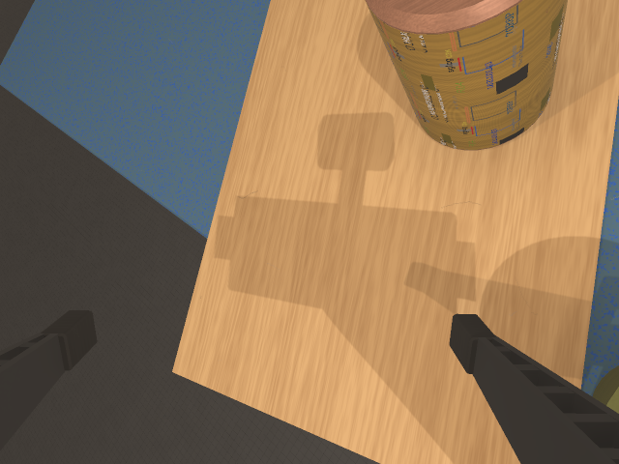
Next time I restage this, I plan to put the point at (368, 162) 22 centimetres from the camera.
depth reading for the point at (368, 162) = 25.5 centimetres
